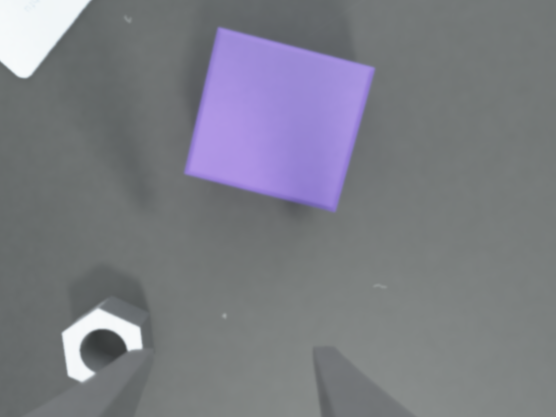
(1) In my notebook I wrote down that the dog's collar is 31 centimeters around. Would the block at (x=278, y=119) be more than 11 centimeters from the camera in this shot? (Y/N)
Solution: Y
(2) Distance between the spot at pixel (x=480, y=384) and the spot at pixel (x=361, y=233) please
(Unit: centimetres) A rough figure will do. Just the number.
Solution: 7
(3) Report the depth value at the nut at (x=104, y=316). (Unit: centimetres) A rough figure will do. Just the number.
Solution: 17
